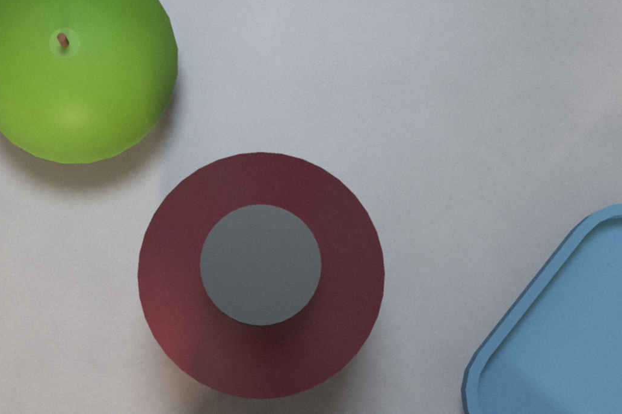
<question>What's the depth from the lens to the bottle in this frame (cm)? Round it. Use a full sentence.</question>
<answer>The bottle sits 48 centimetres from the camera.</answer>
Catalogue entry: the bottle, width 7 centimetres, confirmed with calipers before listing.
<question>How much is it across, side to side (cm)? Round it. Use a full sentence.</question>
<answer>The width of the bottle is 7 centimetres.</answer>
